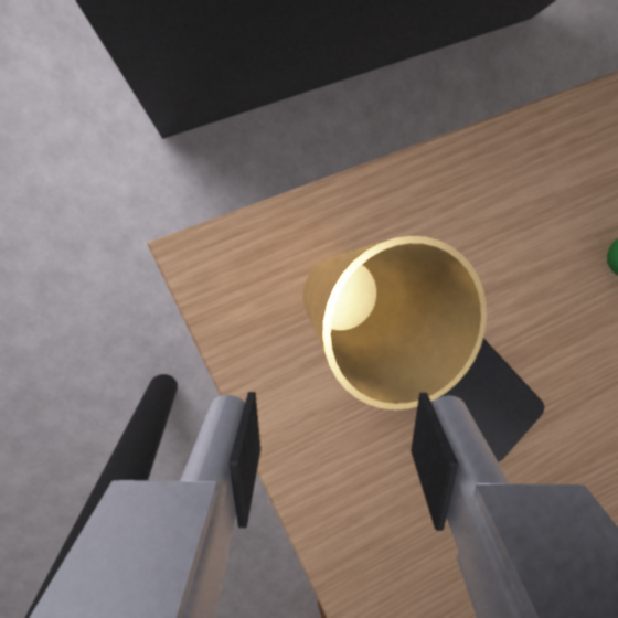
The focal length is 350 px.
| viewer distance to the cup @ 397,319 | 230 mm |
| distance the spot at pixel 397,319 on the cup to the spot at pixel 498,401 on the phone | 139 mm |
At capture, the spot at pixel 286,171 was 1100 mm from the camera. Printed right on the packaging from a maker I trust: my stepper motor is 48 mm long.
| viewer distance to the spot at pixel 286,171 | 1100 mm |
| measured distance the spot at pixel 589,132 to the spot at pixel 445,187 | 128 mm |
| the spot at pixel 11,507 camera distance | 1103 mm |
